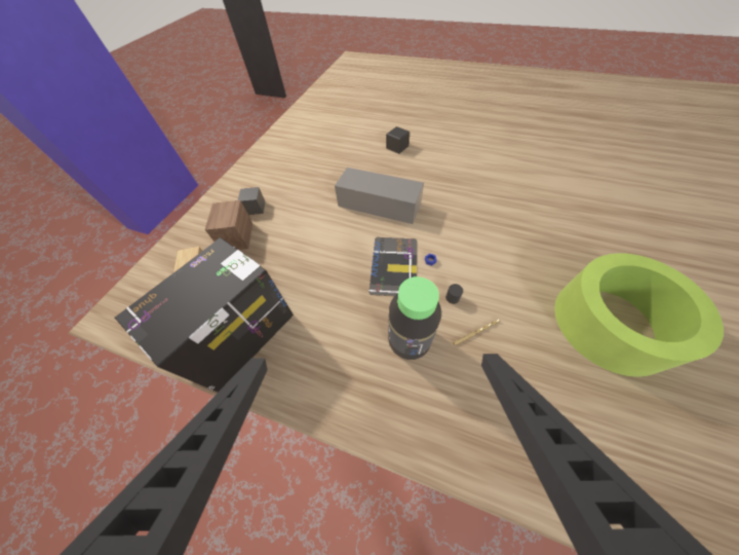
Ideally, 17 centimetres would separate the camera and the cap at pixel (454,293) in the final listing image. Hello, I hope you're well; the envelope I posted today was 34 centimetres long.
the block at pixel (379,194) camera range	35 centimetres.
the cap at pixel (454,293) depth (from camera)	29 centimetres.
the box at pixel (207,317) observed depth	21 centimetres.
